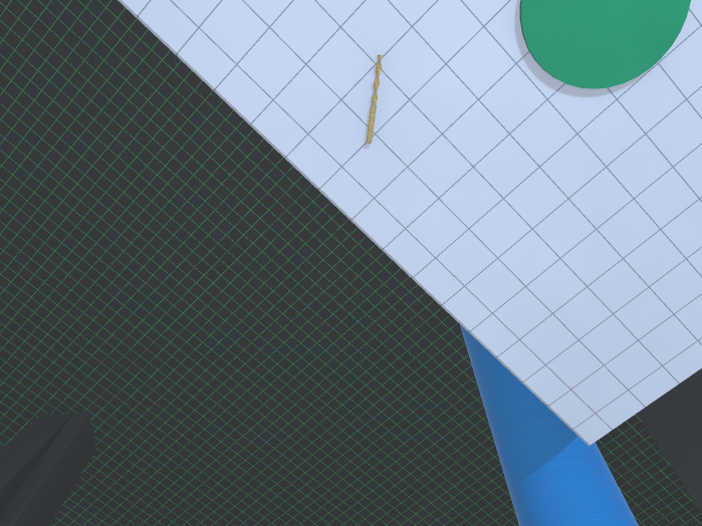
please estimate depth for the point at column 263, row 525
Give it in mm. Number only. 1724
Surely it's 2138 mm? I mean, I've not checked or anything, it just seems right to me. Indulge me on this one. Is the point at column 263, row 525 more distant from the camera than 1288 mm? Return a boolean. true
